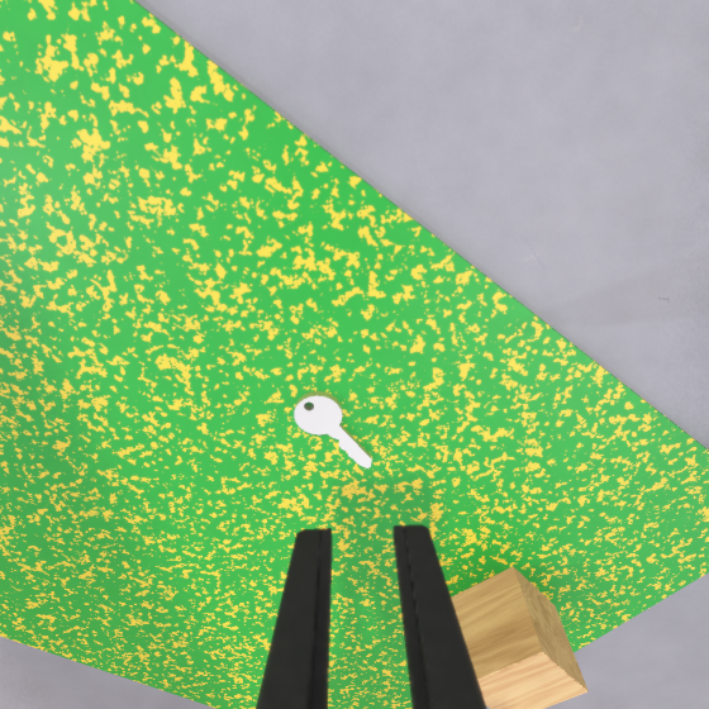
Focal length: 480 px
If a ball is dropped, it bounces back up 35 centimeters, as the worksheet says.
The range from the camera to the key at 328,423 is 18.8 centimeters.
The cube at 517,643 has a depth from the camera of 20.9 centimeters.
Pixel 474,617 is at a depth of 23.1 centimeters.
